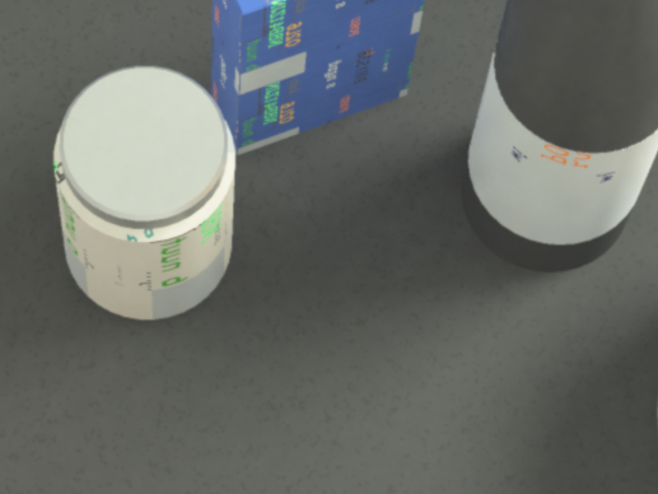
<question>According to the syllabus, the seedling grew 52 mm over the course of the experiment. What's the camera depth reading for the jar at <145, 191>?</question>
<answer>approximately 1178 mm</answer>
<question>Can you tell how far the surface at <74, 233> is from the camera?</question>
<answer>approximately 1225 mm</answer>
